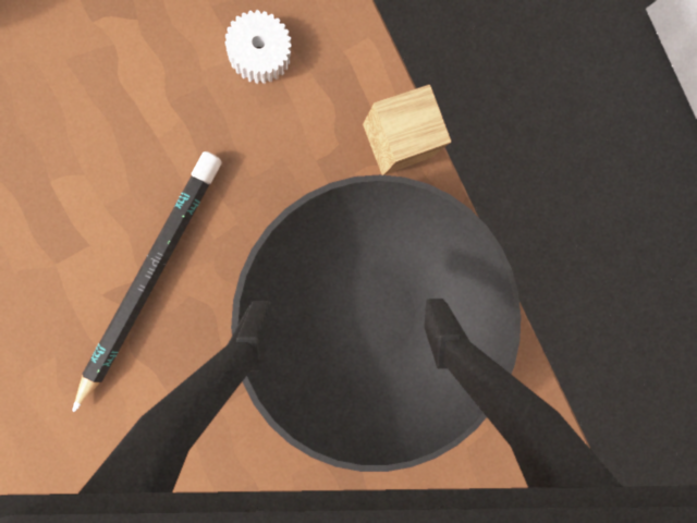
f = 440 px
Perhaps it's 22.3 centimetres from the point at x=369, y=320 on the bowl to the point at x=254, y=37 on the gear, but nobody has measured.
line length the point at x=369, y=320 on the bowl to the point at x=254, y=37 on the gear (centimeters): 16.7
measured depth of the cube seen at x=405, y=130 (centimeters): 22.5
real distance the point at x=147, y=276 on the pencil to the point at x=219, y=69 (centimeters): 12
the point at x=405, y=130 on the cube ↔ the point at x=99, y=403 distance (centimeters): 21.4
